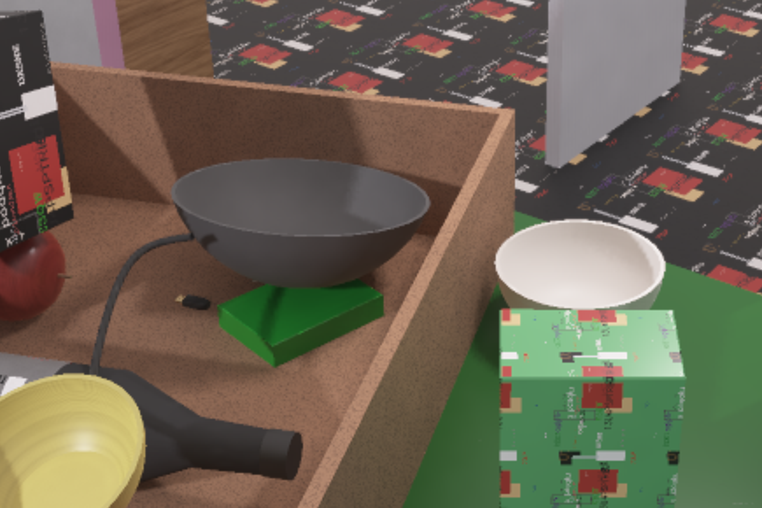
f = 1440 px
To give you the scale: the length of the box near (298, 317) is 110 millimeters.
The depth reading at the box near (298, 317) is 1117 millimeters.
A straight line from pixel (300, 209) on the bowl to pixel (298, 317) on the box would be 143 millimeters long.
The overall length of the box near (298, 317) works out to 110 millimeters.
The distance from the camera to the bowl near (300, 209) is 1228 millimeters.
